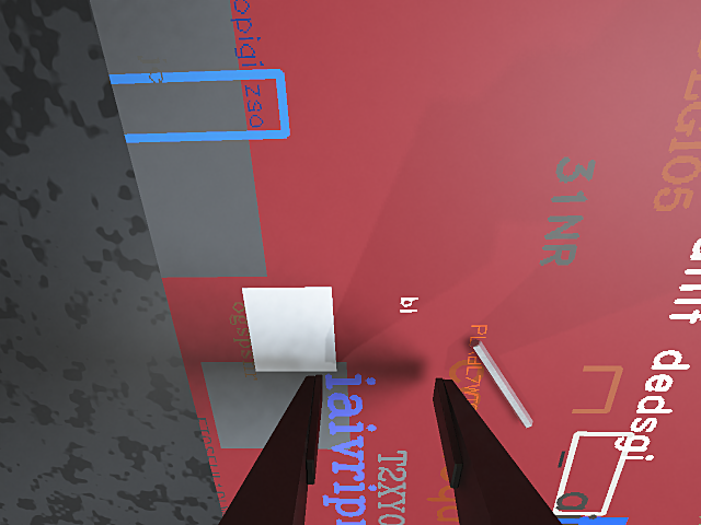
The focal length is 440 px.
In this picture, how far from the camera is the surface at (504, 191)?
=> 124mm
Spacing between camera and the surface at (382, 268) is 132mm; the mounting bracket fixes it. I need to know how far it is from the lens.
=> 132mm
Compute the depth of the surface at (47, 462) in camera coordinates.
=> 178mm
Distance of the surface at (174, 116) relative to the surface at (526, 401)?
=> 142mm
